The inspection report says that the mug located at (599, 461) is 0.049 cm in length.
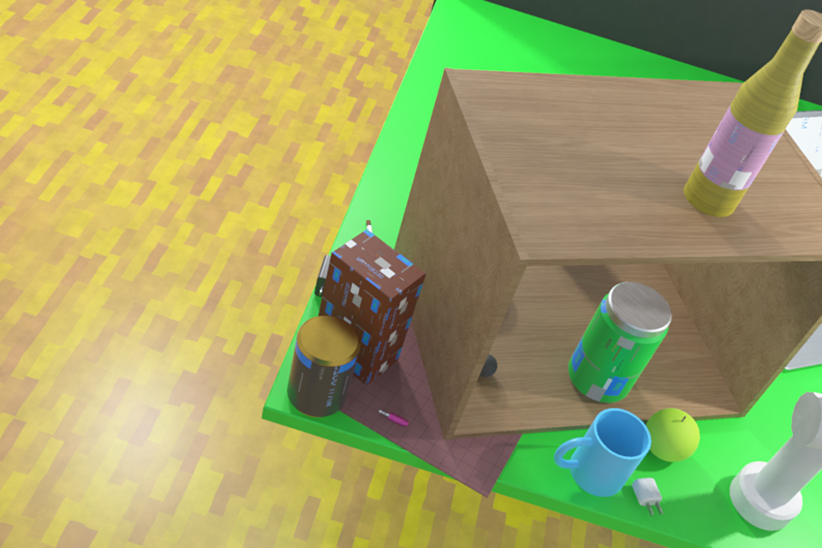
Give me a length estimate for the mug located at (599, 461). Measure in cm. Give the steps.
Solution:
0.049 cm can't be right, so I'll go by the picture.
Depth ≈ 111.2 cm
Edges: (576, 482), (637, 417)
Span in the image = √((637 - 576)² + (482 - 417)²) = 89 px
Focal length ≈ 920 px
Actual span = depth × span in the image / focal length = 111.2 × 89 / 920 = 10.8 cm
